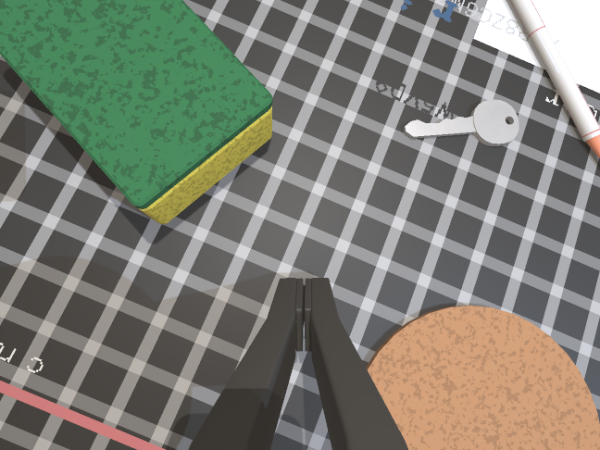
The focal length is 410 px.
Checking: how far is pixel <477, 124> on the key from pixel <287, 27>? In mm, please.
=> 96 millimeters
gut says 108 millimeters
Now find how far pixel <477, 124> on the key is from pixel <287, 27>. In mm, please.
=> 96 millimeters
